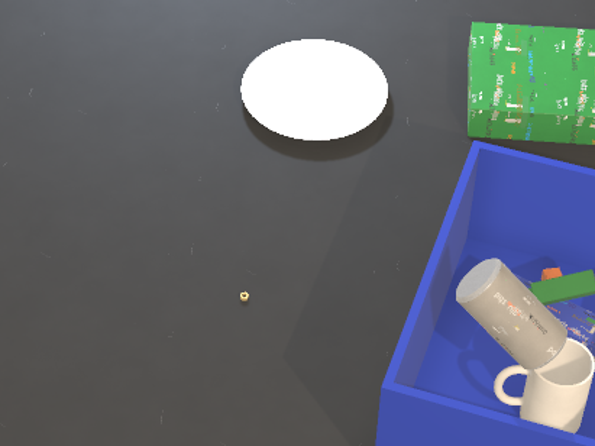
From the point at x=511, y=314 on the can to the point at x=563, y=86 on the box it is 0.55 m.
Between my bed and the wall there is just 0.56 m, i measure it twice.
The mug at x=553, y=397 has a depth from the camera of 1.86 m.
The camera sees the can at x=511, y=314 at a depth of 1.8 m.
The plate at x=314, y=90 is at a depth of 2.31 m.
